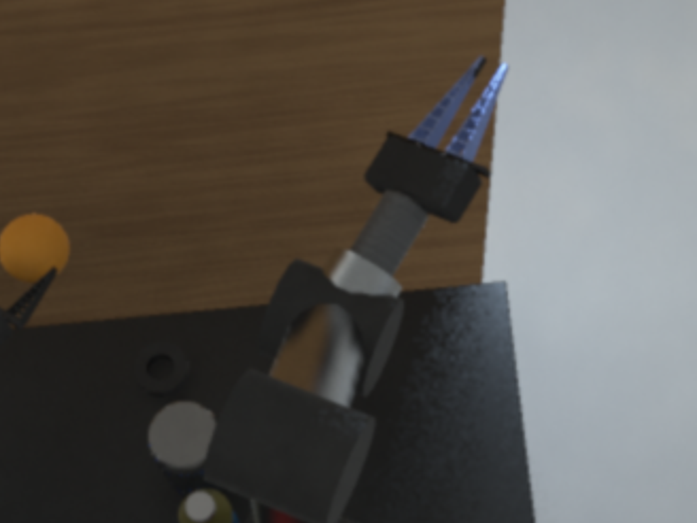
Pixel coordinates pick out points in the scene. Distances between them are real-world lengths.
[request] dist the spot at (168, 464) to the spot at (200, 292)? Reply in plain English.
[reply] Around 2.5 ft, point to point.
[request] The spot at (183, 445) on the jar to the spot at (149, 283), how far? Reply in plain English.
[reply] About 2.3 ft apart.
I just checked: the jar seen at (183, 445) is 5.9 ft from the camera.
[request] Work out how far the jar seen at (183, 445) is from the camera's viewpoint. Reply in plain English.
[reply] 5.9 ft from the camera.
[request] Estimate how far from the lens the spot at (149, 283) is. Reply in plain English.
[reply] 8.1 ft.
